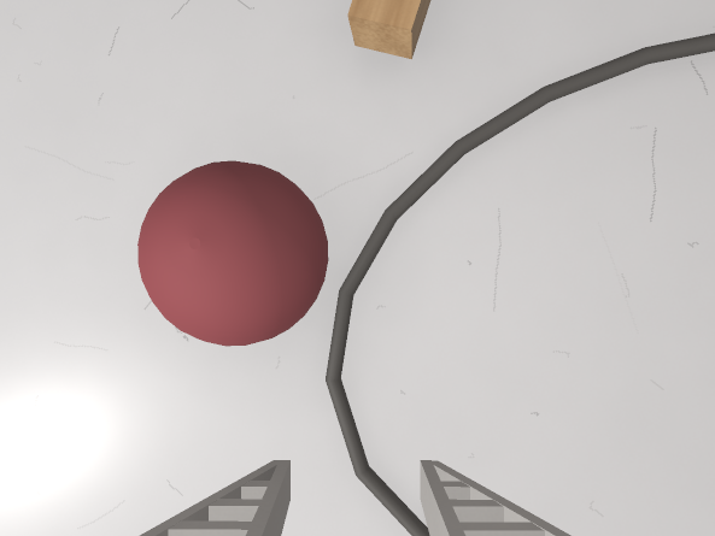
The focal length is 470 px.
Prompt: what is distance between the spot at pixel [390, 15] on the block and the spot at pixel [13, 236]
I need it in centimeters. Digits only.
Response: 16.9

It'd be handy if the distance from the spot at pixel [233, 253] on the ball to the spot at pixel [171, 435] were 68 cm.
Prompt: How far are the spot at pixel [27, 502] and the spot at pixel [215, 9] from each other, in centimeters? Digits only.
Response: 20.6

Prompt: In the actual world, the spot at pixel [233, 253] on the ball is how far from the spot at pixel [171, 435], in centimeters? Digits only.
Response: 9.5

